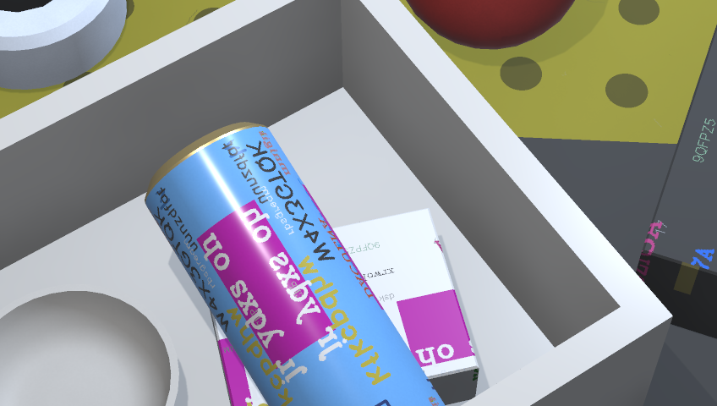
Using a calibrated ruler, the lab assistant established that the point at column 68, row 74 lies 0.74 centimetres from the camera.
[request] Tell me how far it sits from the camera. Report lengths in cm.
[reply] I think there's been a mix-up: it looks like 68.4 centimetres, not 0.74 centimetres.
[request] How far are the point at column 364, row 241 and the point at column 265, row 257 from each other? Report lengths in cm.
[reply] Estimated: 6.5 centimetres.
